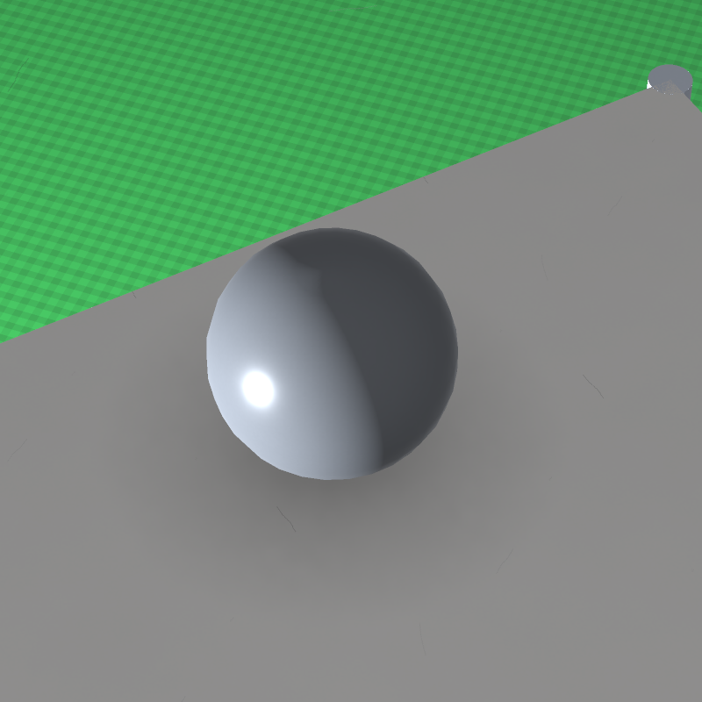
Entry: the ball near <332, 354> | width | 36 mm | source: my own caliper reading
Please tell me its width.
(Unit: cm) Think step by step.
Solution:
Physical span = 3.6 cm, as given
So the width is 3.6 cm.
